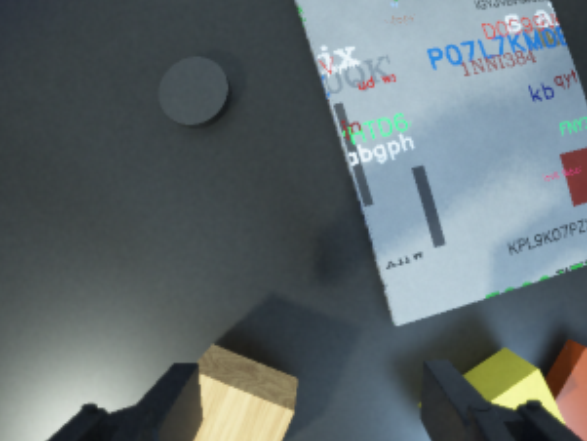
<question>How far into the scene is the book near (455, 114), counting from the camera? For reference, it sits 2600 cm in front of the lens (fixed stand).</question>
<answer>2600 cm can't be right. It looks like about 22.3 cm.</answer>
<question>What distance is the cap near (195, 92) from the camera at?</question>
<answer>approximately 22.7 cm</answer>
